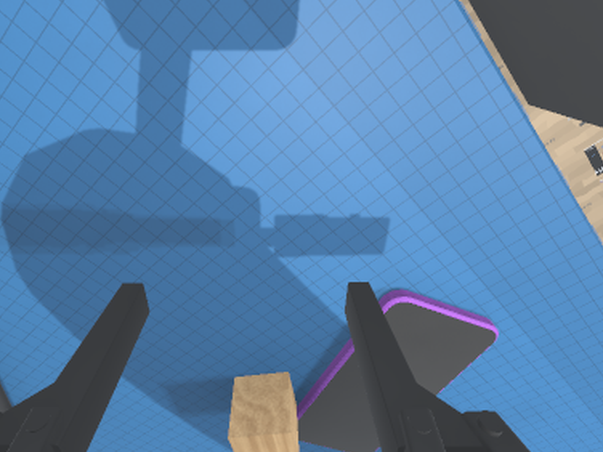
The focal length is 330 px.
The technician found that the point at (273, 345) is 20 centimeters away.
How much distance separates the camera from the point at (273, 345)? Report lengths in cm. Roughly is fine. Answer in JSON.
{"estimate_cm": 20}

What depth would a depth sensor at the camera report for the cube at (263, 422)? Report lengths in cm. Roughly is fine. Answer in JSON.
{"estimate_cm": 19}

